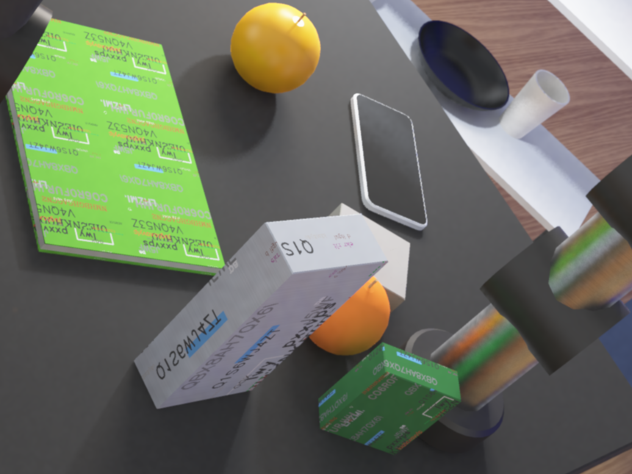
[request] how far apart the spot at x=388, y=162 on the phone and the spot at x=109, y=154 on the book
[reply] 324 mm.
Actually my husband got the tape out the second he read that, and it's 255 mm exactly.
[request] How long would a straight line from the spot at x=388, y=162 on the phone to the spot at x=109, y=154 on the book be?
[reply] 255 mm.
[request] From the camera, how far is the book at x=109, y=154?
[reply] 946 mm.
